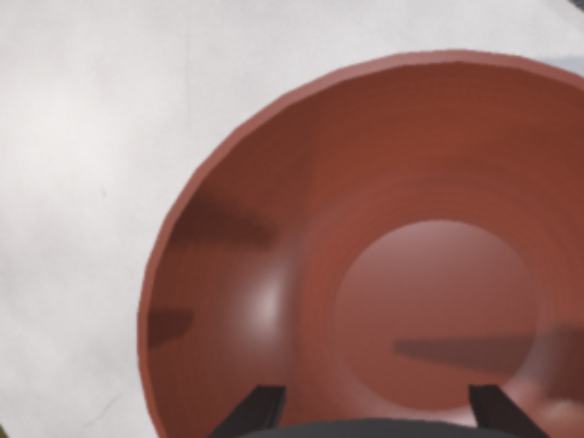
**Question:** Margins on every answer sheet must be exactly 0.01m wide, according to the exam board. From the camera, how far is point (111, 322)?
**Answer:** 0.217m.

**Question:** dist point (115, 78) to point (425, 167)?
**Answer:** 0.112m.

